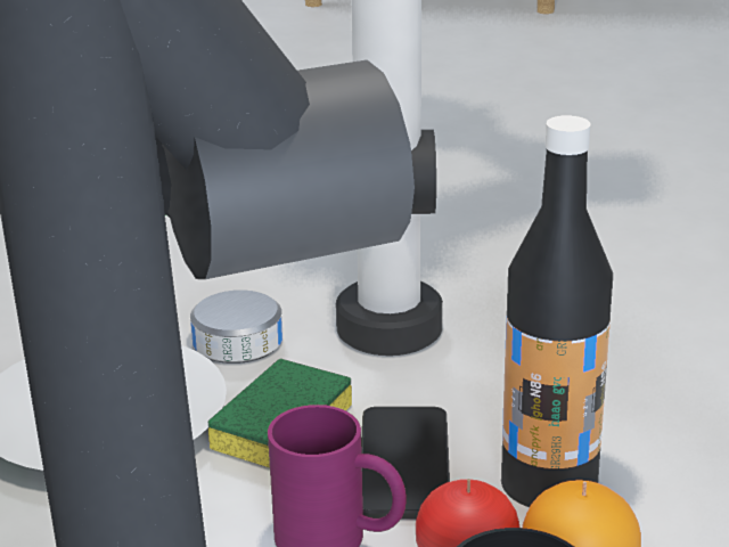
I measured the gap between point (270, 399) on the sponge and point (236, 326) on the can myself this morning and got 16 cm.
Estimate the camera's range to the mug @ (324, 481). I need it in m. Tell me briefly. The mug @ (324, 481) has a depth from the camera of 1.303 m.
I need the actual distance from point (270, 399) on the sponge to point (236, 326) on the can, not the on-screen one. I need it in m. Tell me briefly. The distance from point (270, 399) on the sponge to point (236, 326) on the can is 0.16 m.
